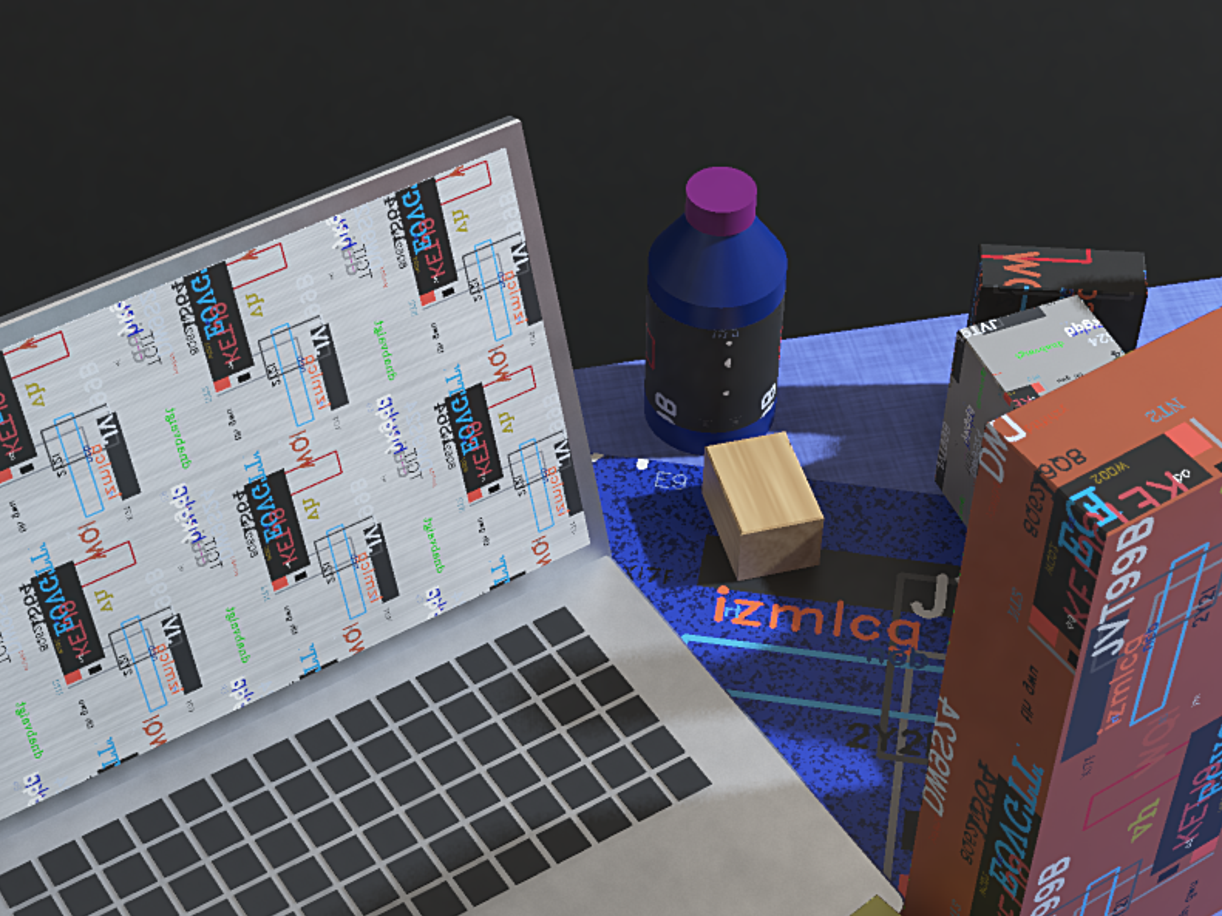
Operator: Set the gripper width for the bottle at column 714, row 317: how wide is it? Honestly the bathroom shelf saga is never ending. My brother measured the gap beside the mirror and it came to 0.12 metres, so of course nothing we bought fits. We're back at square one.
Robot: around 0.059 metres
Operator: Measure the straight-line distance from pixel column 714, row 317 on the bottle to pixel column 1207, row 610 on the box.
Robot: around 0.342 metres
